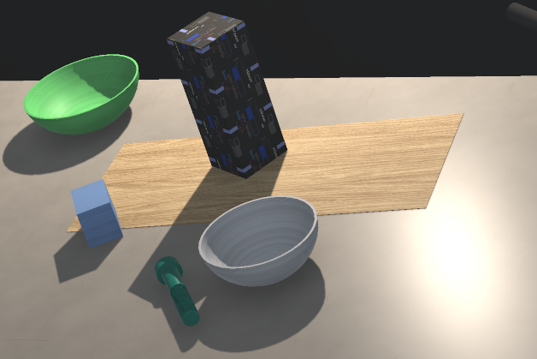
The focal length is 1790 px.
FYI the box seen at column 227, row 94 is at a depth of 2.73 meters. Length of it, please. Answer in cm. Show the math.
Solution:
Distance from the camera ~ 273.0 cm, as given
Edges: (200, 17), (256, 171)
Size in pixels = sqrt((256 - 200)**2 + (171 - 17)**2) = 164 px
Real size = distance from the camera * size in pixels / focal length = 273.0 * 164 / 1790 = 25.0 cm
